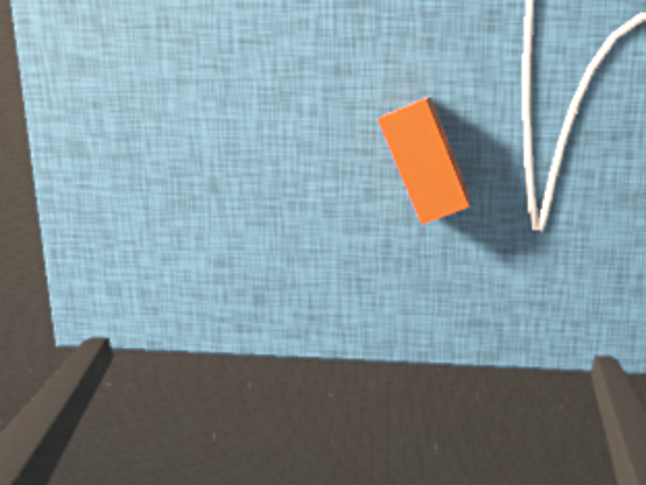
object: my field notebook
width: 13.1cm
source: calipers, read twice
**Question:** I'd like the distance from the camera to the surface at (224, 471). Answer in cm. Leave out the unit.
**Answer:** 135.9

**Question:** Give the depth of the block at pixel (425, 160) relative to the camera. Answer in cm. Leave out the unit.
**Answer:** 29.5

